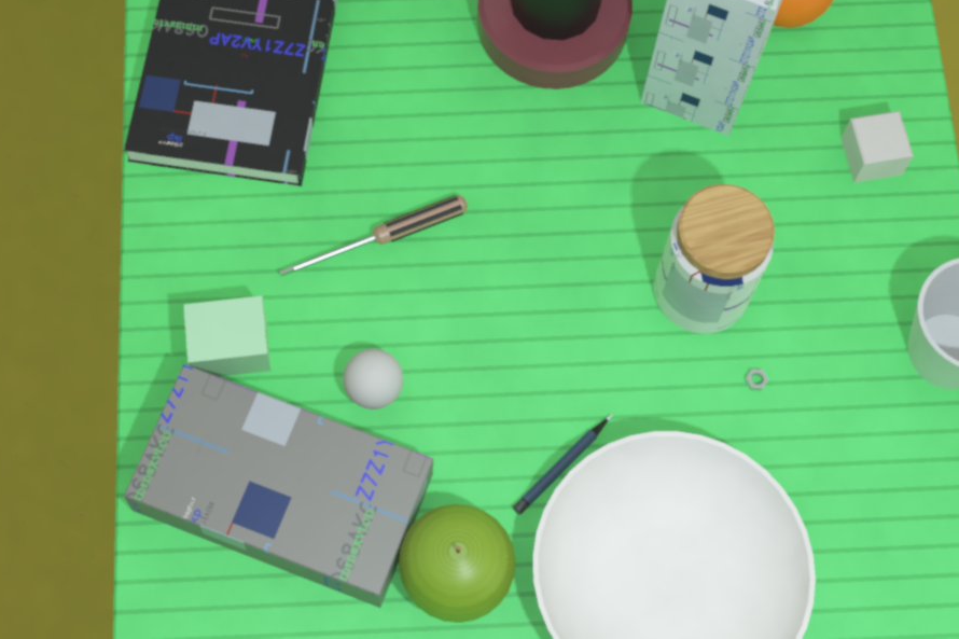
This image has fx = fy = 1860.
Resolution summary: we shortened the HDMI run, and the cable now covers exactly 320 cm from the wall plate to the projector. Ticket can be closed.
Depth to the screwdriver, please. around 127.8 cm
